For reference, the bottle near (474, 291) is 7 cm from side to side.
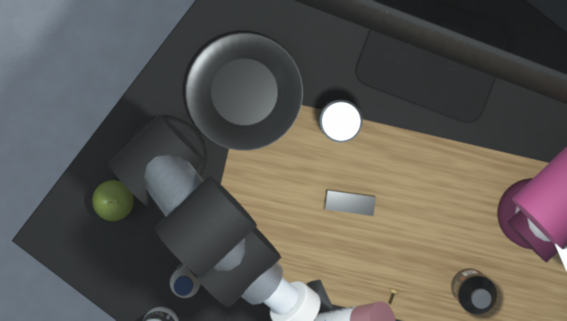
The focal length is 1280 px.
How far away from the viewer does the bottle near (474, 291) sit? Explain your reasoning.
True span = 7.0 cm, as given
Endpoints: (460, 304), (487, 277)
Span in pixels = sqrt((487 - 460)^2 + (304 - 277)^2) = 38 px
Distance = focal length * true span / span in pixels = 1280 * 7.0 / 38 = 235.8 cm
